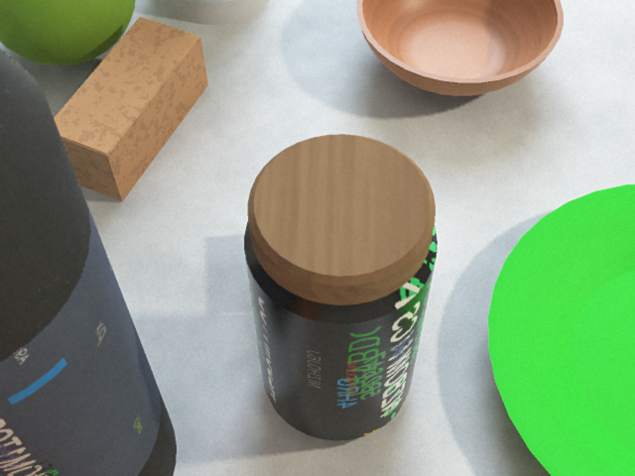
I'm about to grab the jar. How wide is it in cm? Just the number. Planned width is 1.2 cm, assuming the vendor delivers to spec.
5.6
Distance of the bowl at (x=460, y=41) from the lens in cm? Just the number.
46
